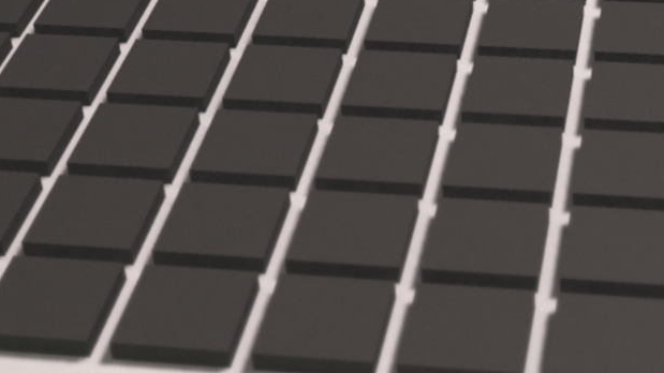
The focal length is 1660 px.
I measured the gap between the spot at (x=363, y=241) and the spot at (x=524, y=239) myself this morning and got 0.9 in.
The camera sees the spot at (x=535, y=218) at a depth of 9.3 in.
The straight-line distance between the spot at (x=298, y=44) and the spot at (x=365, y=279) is 2.5 in.
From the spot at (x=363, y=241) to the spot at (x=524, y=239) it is 0.9 in.
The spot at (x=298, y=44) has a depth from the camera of 11.1 in.
